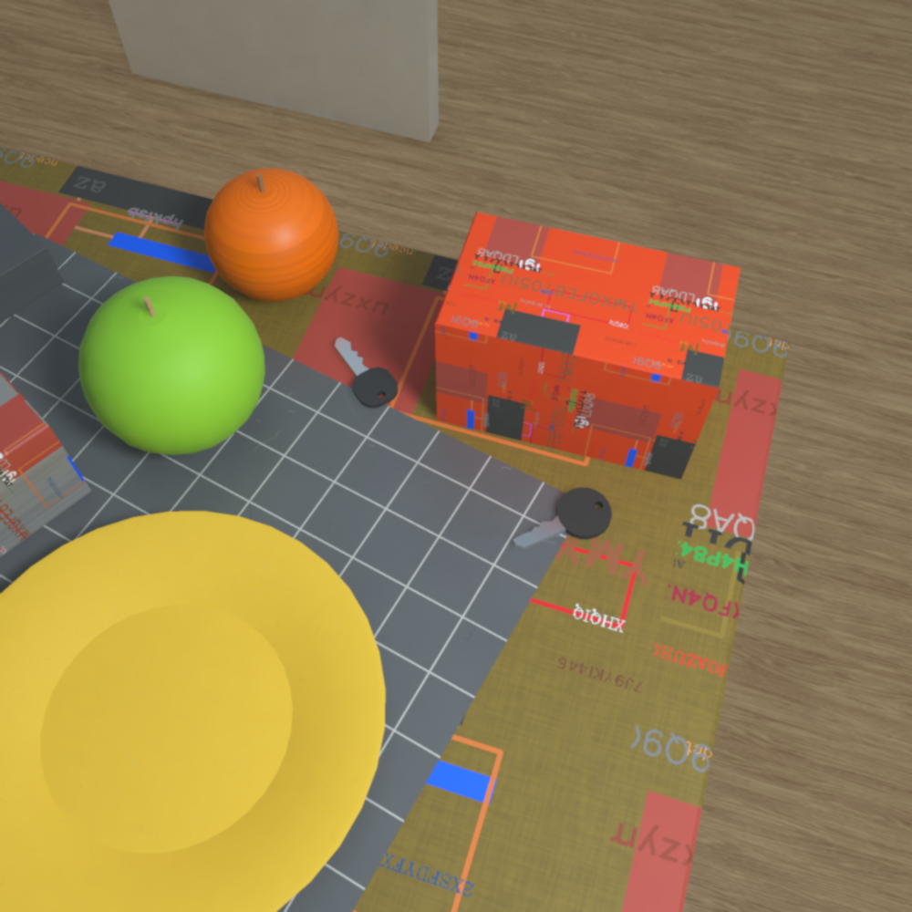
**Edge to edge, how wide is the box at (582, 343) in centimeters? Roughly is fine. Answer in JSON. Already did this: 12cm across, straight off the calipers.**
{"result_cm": 12}

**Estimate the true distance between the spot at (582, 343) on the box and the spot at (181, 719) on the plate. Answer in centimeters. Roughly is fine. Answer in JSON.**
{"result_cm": 23}

